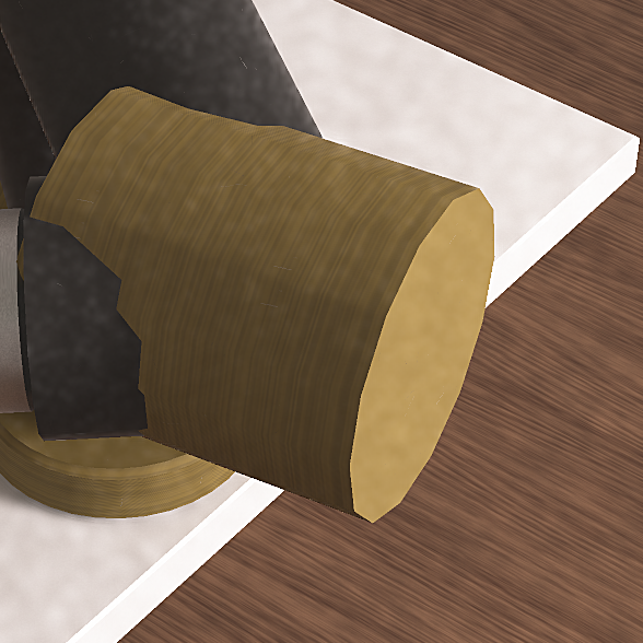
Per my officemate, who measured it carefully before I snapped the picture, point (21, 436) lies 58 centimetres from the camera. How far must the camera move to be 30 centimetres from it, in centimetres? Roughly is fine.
28 centimetres

